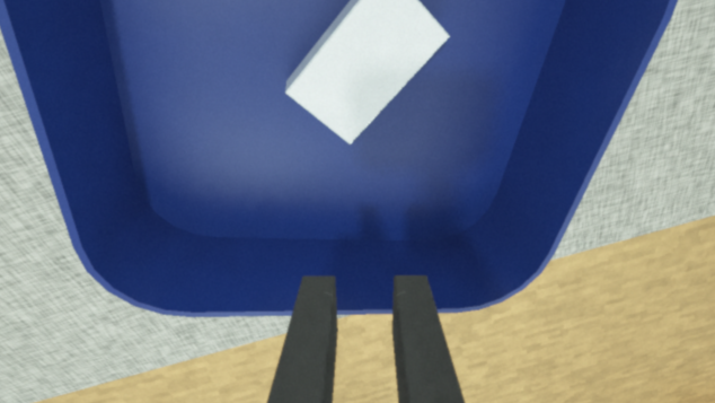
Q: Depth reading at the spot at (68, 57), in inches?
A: 6.1 inches
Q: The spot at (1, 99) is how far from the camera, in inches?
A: 7.8 inches
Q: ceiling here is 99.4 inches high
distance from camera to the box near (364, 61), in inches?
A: 7.2 inches
